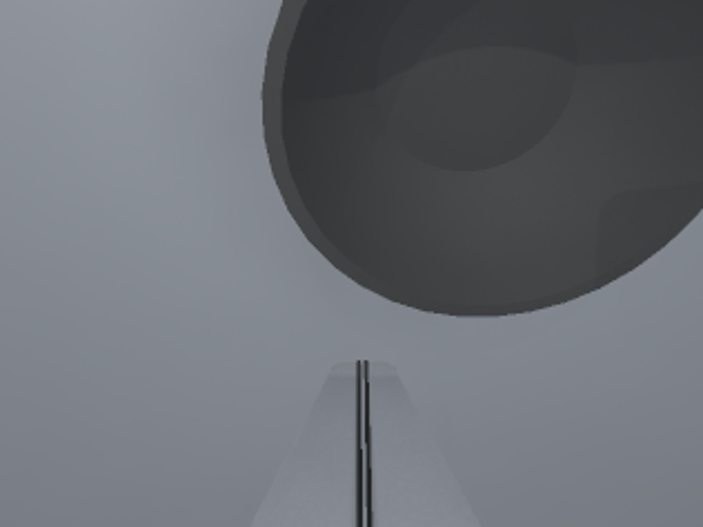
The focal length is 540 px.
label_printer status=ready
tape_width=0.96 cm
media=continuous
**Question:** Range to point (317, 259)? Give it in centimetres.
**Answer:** 13.6 cm.

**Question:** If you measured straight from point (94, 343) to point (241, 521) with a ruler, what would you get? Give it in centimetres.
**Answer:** 8.8 cm.

